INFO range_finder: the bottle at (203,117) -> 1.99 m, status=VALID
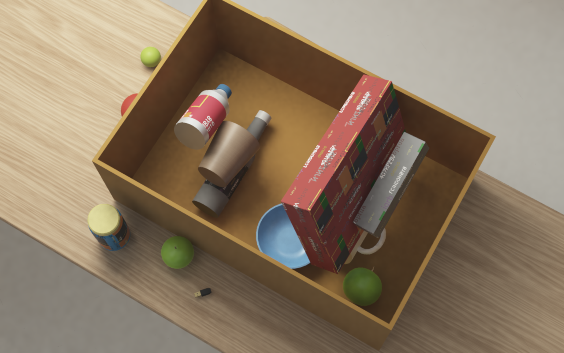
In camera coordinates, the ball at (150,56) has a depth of 2.24 m.
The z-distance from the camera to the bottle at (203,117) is 1.99 m.
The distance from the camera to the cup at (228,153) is 2.02 m.
